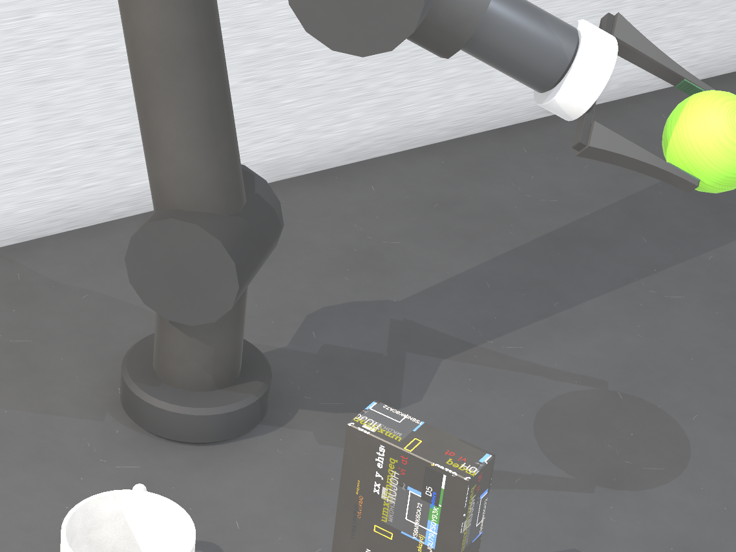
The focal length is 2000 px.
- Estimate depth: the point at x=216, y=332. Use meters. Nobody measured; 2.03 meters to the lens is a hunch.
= 1.54
